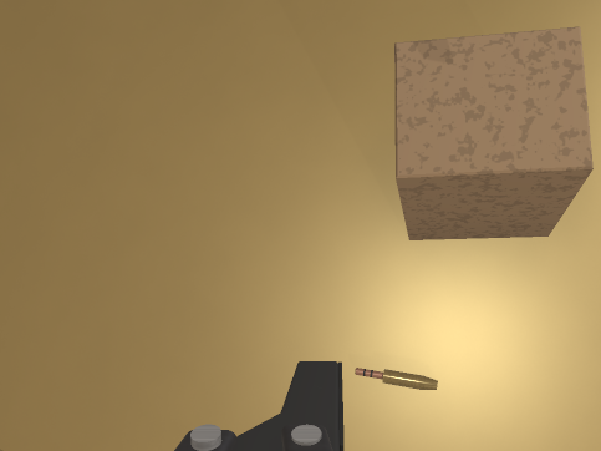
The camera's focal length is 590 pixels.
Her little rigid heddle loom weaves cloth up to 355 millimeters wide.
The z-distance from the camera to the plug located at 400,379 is 274 millimeters.
